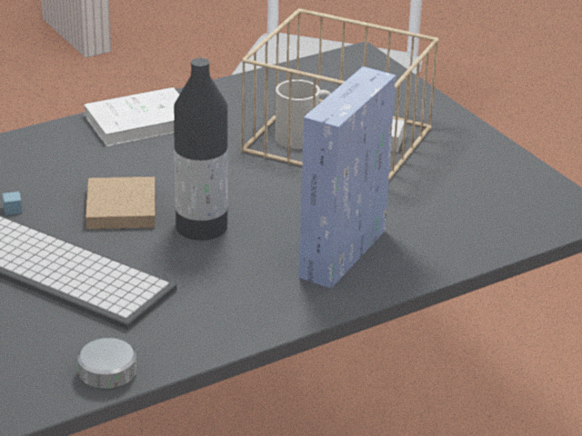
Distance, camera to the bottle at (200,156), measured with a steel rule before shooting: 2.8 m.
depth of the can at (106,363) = 2.5 m
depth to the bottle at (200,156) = 2.8 m
